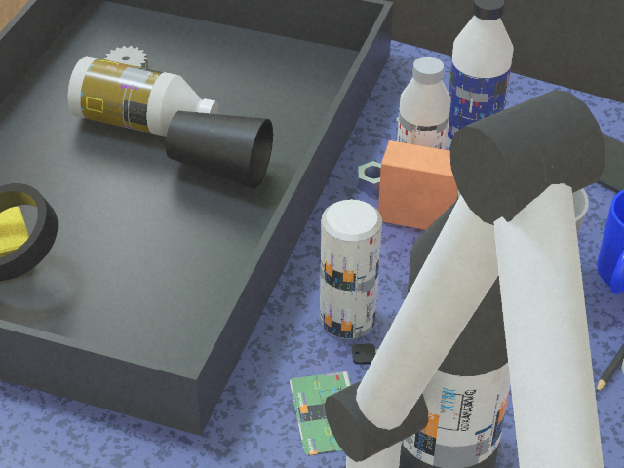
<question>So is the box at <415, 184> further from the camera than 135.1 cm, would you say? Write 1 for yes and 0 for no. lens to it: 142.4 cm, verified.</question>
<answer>1</answer>
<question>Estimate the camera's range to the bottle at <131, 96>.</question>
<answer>The distance between the lens and the bottle at <131, 96> is 154 cm.</answer>
